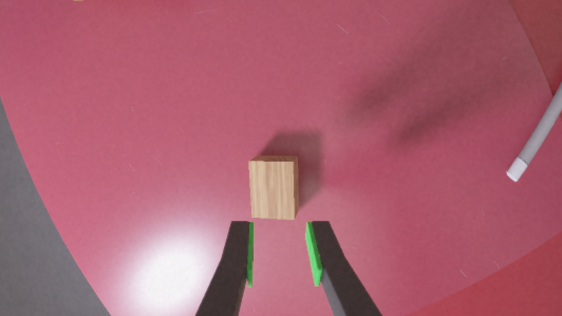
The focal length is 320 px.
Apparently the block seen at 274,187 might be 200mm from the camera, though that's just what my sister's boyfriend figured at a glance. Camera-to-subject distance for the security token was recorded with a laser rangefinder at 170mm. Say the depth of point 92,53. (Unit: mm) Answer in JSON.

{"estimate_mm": 207}

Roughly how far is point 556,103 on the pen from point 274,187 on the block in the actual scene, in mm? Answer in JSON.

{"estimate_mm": 177}

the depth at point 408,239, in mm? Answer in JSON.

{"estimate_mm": 184}

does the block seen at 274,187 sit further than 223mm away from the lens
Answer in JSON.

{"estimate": false}

